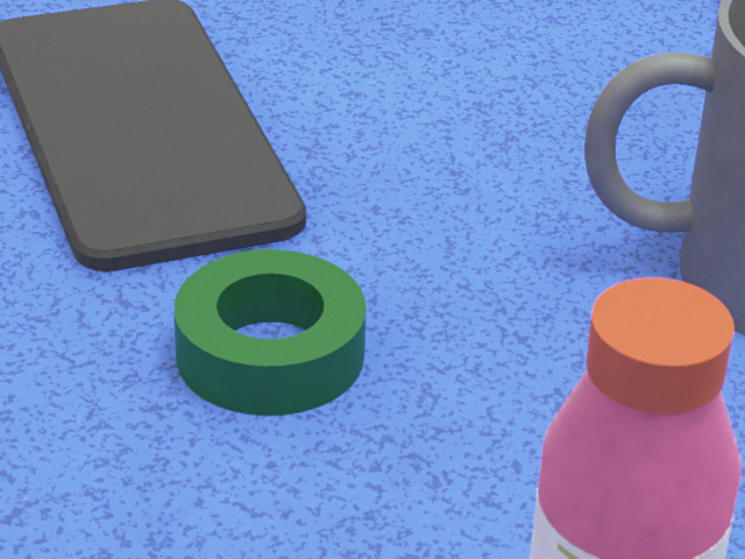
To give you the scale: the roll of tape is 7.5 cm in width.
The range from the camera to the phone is 87.9 cm.
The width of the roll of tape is 7.5 cm.
